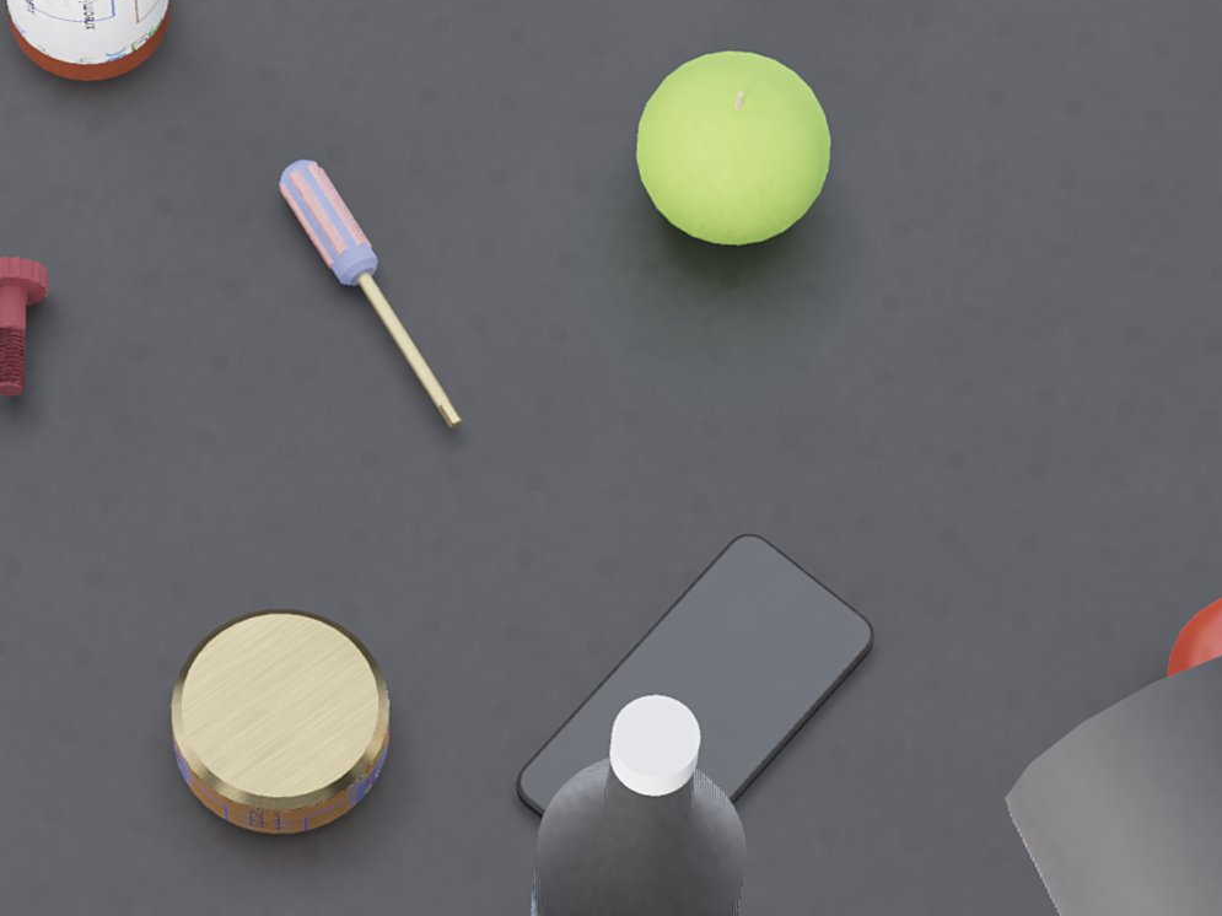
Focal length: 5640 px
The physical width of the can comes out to 0.08 m.
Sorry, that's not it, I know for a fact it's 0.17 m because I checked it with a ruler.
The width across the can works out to 0.17 m.
